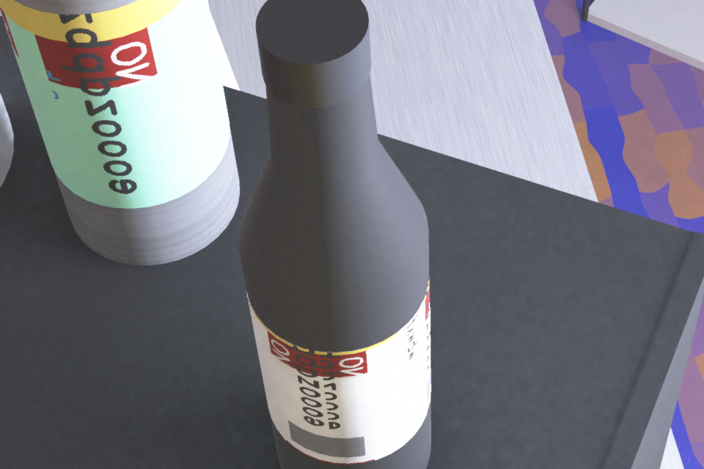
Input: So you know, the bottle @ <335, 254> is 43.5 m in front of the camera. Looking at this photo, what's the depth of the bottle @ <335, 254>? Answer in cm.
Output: I think there's been a mix-up: it looks like 43.5 cm, not 43.5 m.
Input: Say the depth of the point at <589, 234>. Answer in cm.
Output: Roughly 62.9 cm from the viewpoint.
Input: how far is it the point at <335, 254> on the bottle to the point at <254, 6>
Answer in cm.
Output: Straight line: 107.5 cm.
